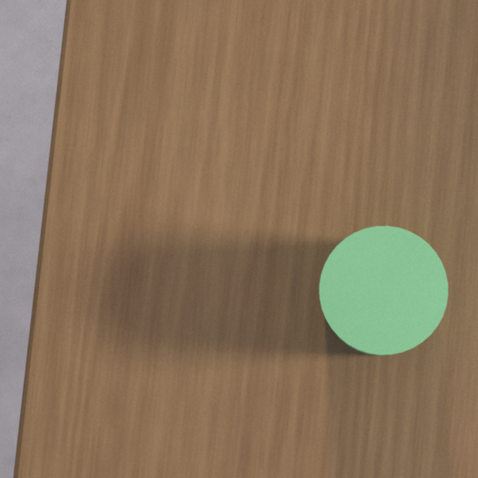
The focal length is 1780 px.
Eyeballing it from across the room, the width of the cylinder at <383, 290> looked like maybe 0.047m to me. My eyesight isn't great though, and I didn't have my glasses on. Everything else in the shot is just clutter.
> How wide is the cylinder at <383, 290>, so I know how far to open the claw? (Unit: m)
Just about 0.04m.
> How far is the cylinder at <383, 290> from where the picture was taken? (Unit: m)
About 0.555m.
